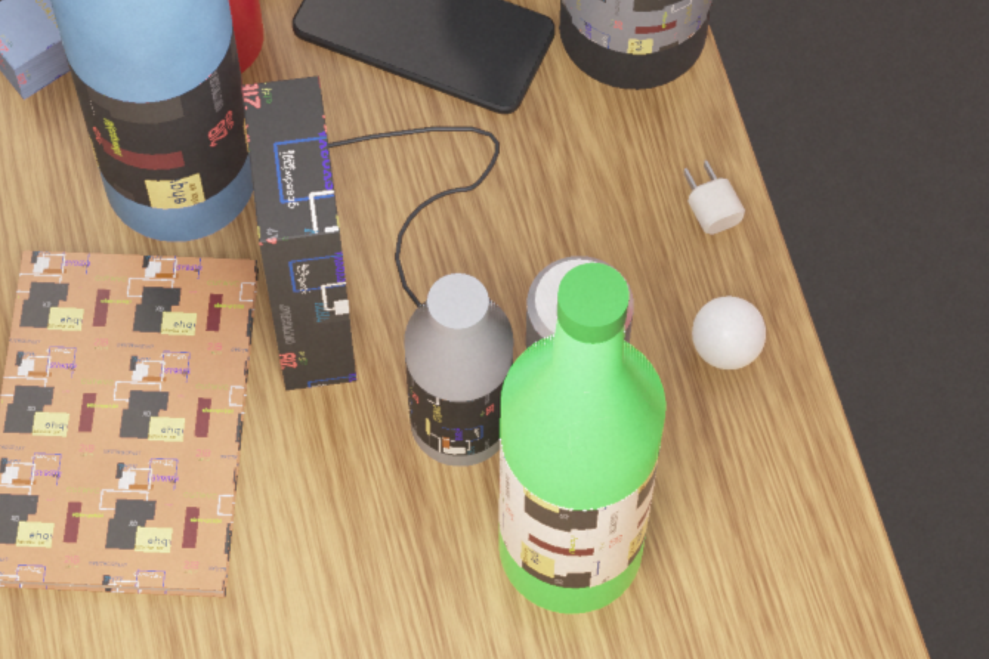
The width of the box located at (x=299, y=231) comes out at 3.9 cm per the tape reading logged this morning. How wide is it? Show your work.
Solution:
Physical size = 3.9 cm, as given
Answer: 3.9 cm
